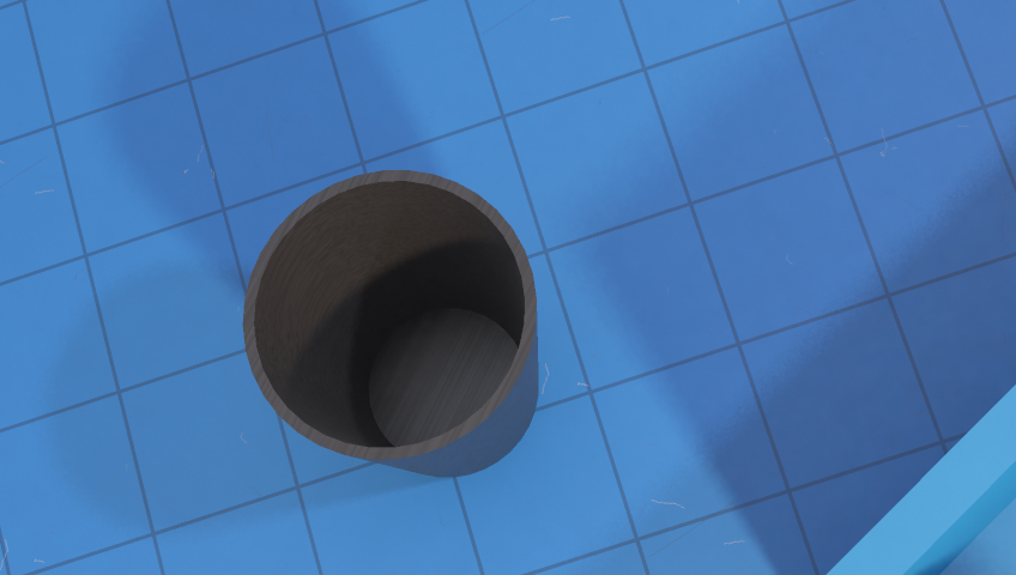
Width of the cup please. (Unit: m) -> 0.076 metres
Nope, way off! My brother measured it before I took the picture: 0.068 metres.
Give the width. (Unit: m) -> 0.068 metres
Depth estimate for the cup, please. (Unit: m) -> 0.542 metres
